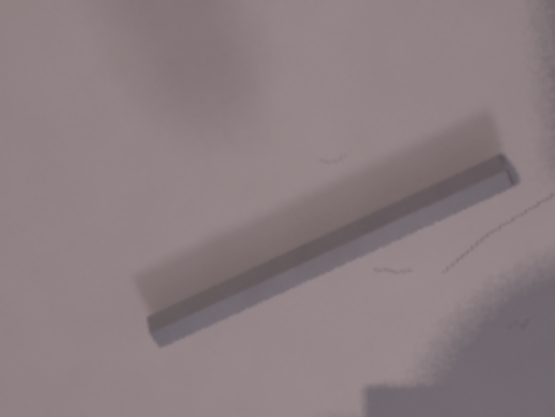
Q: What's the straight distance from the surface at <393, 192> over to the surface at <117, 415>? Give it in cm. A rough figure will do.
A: Somewhere around 7 centimeters.
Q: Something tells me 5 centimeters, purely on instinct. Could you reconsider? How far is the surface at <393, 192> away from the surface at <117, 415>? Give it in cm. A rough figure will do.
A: roughly 7 centimeters
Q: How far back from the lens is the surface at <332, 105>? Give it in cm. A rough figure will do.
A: 14 centimeters.
